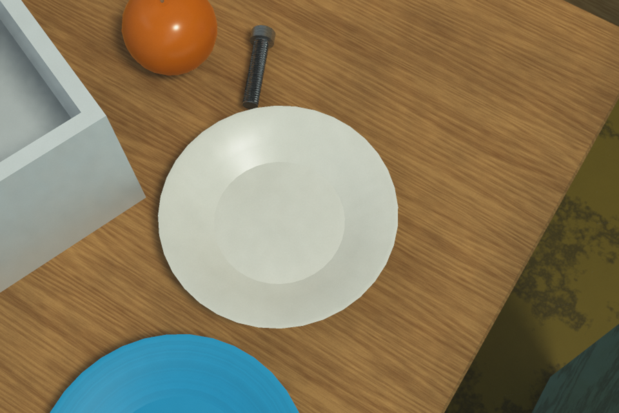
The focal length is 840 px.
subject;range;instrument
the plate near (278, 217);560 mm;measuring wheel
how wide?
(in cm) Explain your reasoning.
Distance ≈ 56.0 cm (from the question)
Edge pixels: (158, 217), (397, 217)
Apparent size = 397 - 158 = 239 px
True size = distance · apparent size / focal length = 56.0 · 239 / 840 = 15.9 cm
